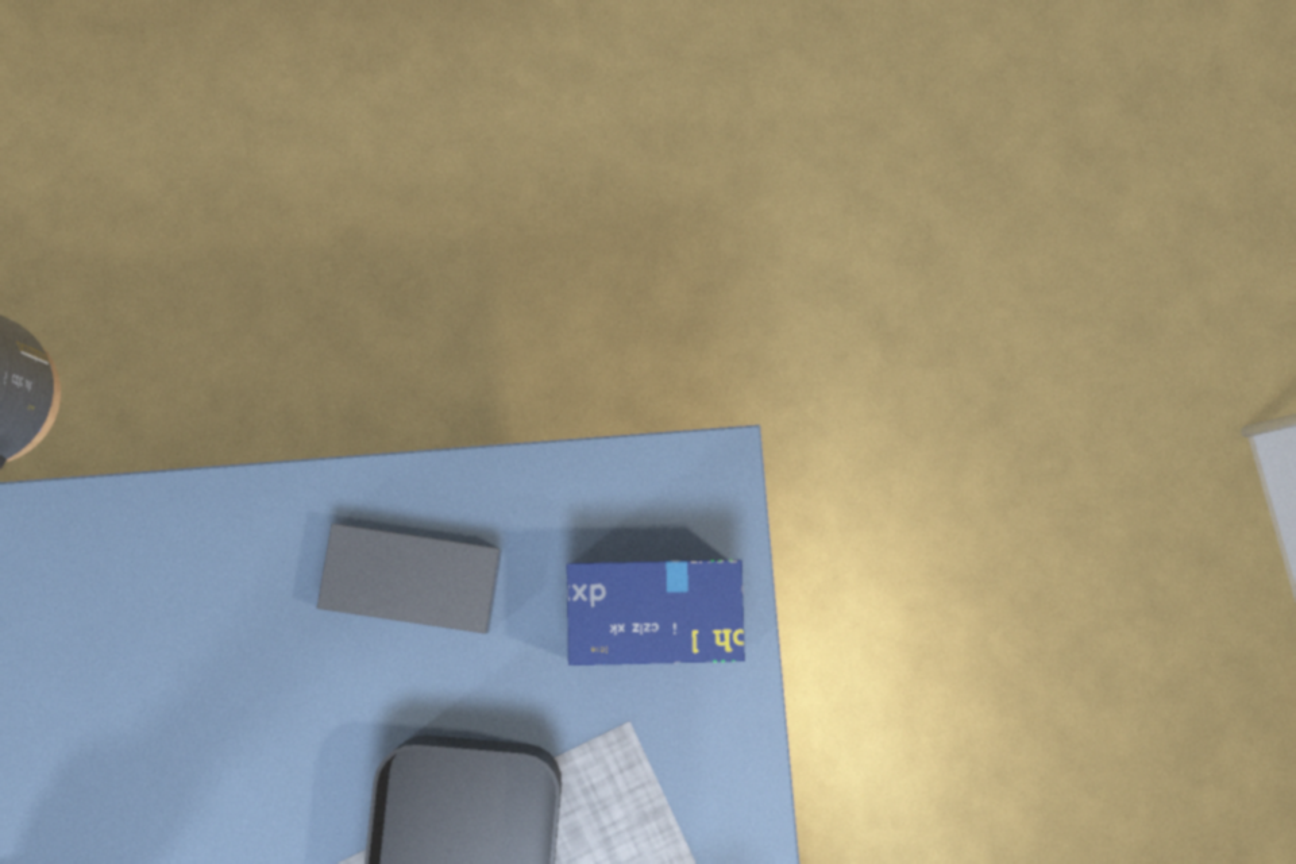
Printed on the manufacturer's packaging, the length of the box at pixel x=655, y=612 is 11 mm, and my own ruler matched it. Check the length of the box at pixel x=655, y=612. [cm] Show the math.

11 mm can't be right, so I'll go by the picture.
Distance from the camera ~ 90.4 cm
Endpoints: (567, 614), (742, 610)
Size in the image = sqrt((742 - 567)**2 + (614 - 610)**2) = 175 px
Focal length ~ 1390 px
Real size = distance from the camera * size in the image / focal length = 90.4 * 175 / 1390 = 11.4 cm
